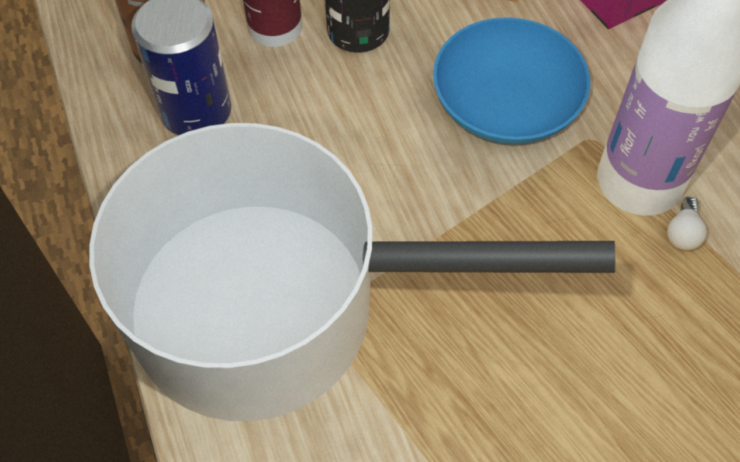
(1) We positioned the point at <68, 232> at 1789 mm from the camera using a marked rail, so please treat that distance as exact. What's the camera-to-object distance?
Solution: 1789 mm
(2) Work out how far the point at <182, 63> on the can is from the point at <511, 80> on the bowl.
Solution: About 308 mm
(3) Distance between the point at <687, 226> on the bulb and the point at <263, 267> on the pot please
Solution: About 349 mm
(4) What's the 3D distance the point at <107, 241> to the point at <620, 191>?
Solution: About 420 mm
